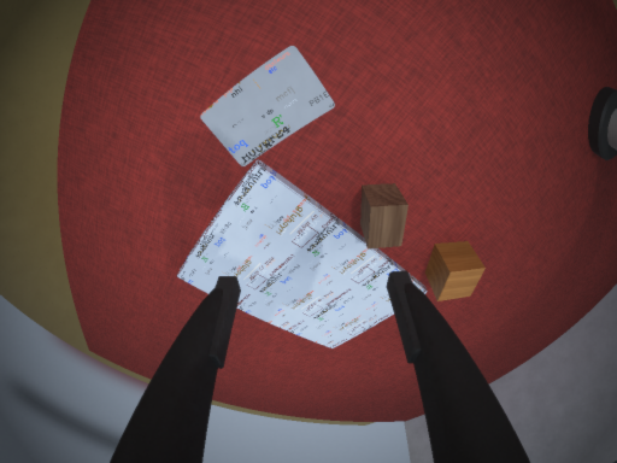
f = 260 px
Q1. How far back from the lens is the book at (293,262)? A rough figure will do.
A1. 25cm

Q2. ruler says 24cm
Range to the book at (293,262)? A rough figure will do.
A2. 24cm

